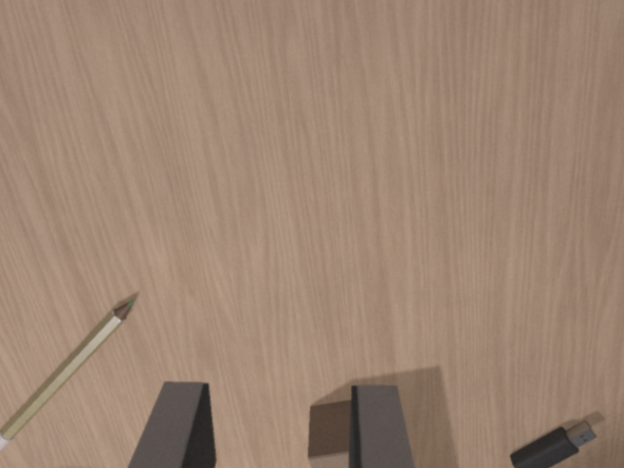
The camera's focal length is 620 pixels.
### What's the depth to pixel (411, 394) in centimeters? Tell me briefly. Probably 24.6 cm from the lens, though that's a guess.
The range from the camera to pixel (411, 394) is 32 cm.

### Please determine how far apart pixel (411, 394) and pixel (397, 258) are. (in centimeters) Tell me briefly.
The vector from pixel (411, 394) to pixel (397, 258) has a length of 8.2 cm.

